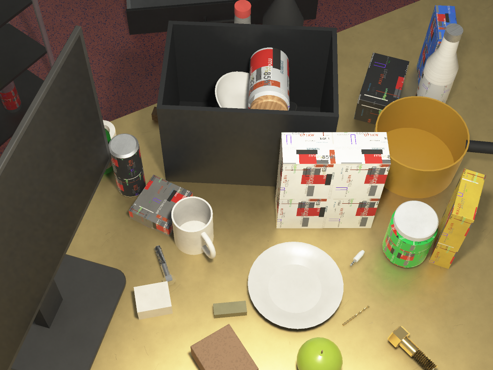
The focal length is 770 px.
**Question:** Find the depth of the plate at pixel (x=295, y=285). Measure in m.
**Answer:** 1.3m.

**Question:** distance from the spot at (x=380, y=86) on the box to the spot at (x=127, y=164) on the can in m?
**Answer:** 0.5m.

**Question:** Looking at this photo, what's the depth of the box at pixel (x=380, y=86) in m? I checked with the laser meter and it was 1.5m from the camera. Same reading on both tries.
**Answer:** 1.5m.

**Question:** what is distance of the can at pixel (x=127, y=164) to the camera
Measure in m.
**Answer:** 1.3m.

